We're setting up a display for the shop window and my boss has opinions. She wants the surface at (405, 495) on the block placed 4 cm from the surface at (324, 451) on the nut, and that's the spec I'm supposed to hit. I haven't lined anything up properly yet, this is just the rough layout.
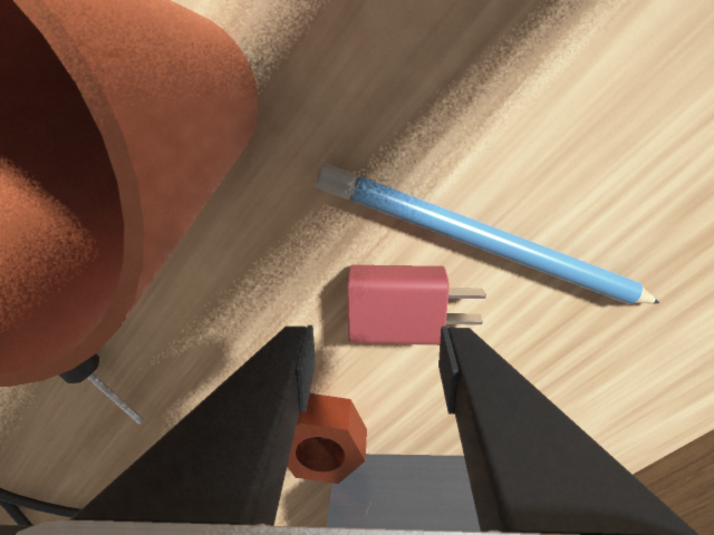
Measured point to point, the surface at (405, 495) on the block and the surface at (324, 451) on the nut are 5 cm apart.
